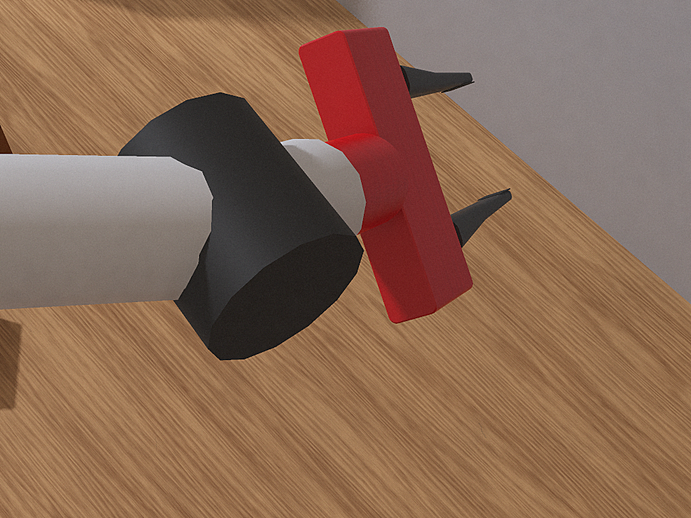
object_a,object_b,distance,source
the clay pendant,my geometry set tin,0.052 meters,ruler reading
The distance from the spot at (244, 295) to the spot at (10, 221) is 0.09 meters.
